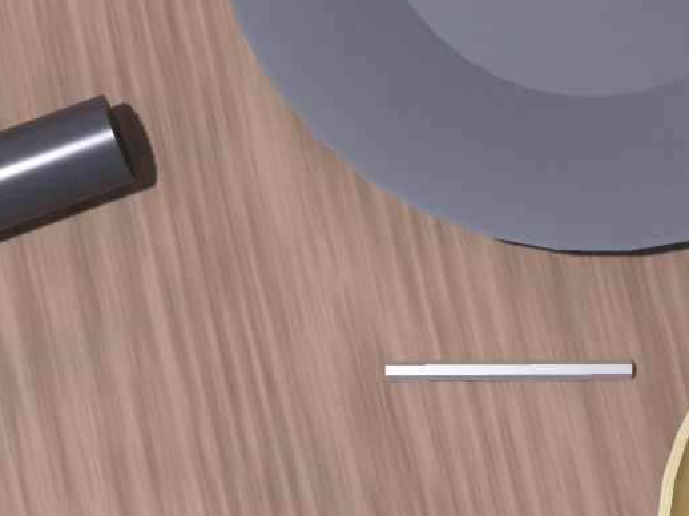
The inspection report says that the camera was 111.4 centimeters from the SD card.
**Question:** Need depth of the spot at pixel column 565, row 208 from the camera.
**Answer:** 50.2 centimeters

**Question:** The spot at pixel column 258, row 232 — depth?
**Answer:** 52.1 centimeters

